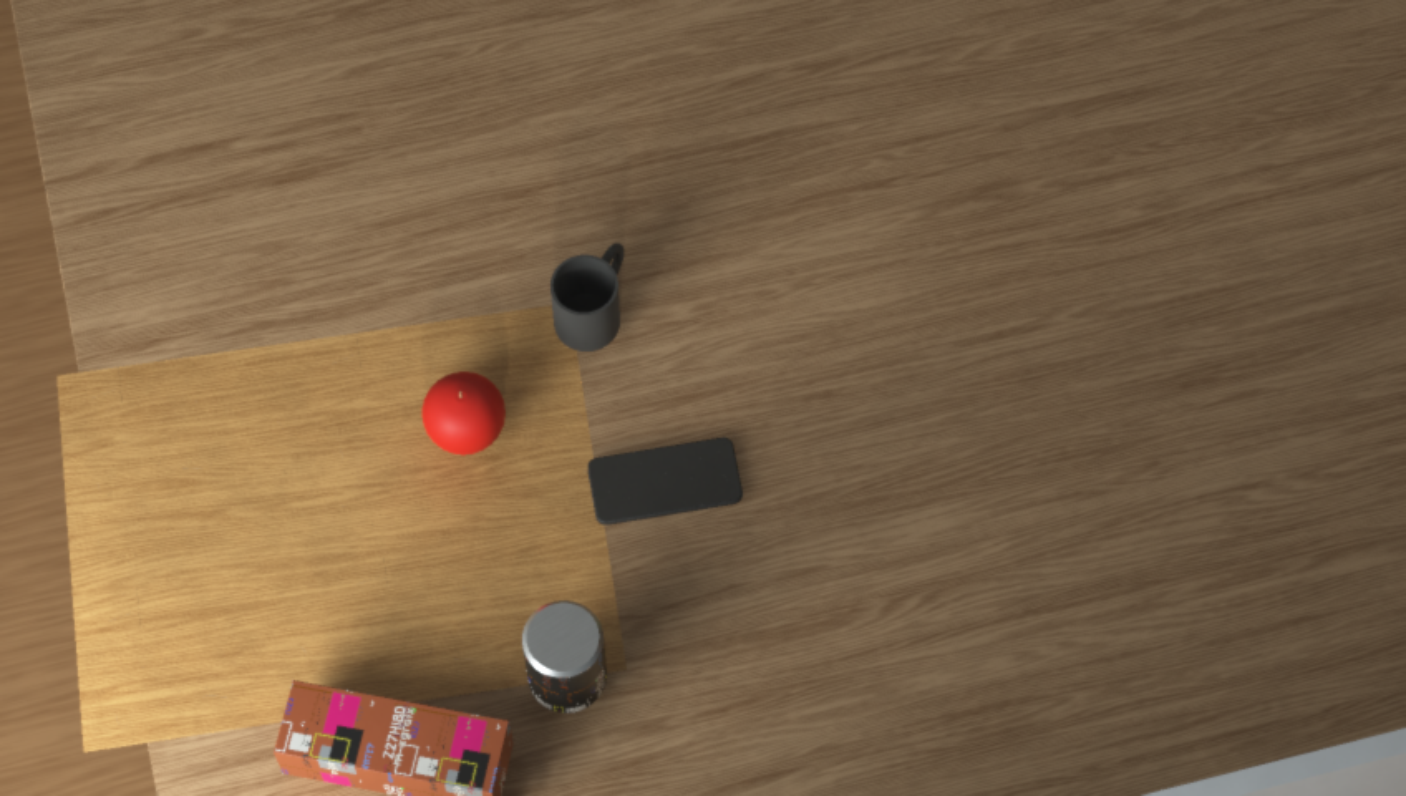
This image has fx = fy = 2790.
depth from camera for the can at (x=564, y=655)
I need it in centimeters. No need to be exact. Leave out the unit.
252

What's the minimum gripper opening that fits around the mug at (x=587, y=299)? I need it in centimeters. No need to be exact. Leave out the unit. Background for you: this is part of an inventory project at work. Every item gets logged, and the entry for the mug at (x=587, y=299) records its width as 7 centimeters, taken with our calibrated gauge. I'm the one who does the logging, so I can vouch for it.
7

